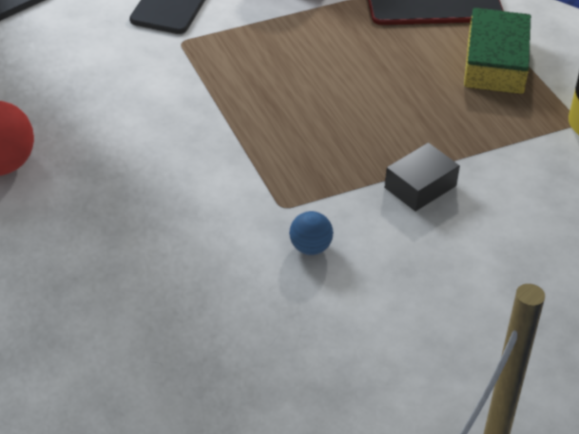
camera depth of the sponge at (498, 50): 141.2 cm
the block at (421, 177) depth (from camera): 127.7 cm
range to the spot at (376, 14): 150.5 cm
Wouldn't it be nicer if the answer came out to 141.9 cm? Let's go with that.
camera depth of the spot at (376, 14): 150.5 cm
